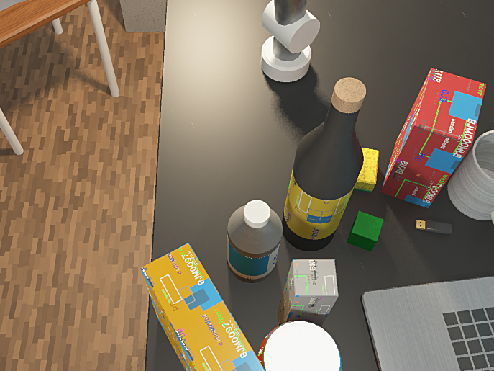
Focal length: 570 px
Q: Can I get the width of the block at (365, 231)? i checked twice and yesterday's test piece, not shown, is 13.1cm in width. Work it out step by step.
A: Depth ~ 76.0 cm
Endpoints: (352, 226), (378, 236)
Apparent size = sqrt((378 - 352)**2 + (236 - 226)**2) = 28 px
True size = depth * apparent size / focal length = 76.0 * 28 / 570 = 3.7 cm
